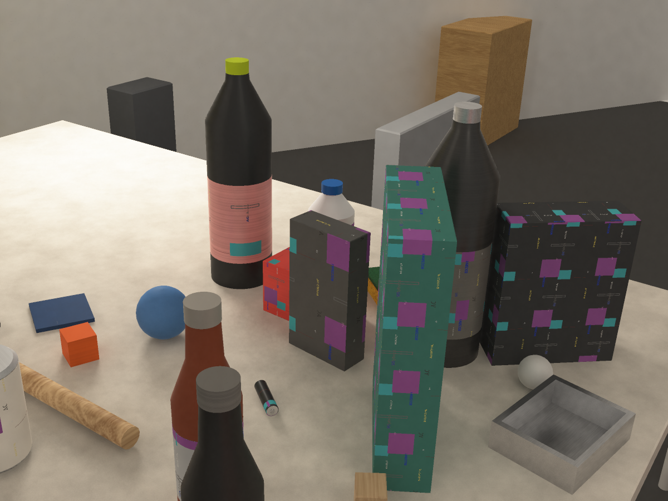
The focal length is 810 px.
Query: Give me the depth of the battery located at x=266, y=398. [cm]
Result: 88.9 centimetres
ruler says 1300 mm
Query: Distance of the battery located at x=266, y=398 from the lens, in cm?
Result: 130 centimetres
